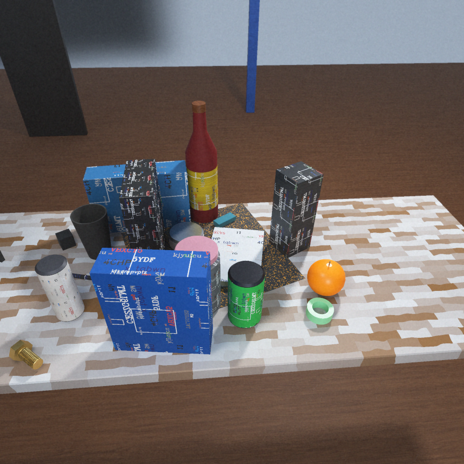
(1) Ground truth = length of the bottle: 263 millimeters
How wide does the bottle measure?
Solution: 63 millimeters.
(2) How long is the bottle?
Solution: 263 millimeters.
